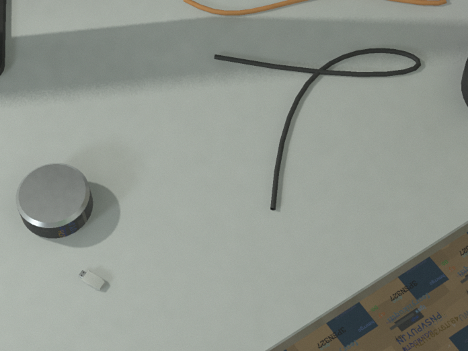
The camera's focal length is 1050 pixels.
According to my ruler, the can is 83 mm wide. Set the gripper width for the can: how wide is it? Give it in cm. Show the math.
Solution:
True size = 8.3 cm (as stated)
There's nothing to calculate: the width is 8.3 cm.
